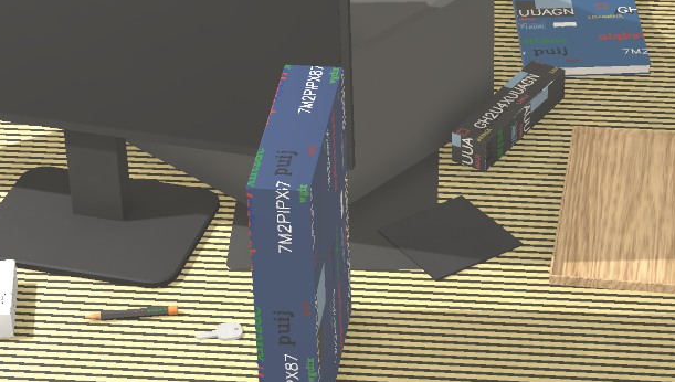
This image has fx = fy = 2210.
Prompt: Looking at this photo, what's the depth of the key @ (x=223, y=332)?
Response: Maybe 2.09 m.

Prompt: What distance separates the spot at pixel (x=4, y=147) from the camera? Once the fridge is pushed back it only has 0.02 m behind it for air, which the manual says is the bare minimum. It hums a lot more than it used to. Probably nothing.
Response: The spot at pixel (x=4, y=147) sits about 2.38 m away.

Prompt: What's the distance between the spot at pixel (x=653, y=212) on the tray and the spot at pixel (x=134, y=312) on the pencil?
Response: Close to 0.54 m.

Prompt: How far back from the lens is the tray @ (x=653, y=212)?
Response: Its depth is about 2.24 m.

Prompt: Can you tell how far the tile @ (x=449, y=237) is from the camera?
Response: Estimated at 2.21 m.

